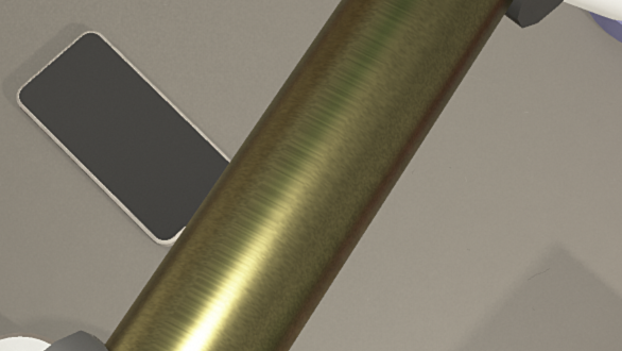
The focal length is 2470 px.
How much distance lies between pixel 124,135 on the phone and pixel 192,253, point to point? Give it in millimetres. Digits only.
667

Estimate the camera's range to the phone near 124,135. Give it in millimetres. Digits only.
1593

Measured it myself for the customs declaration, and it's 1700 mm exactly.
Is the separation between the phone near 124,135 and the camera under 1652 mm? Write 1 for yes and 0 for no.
0

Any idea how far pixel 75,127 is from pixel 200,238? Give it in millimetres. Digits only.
717

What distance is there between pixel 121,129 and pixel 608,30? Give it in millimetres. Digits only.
343

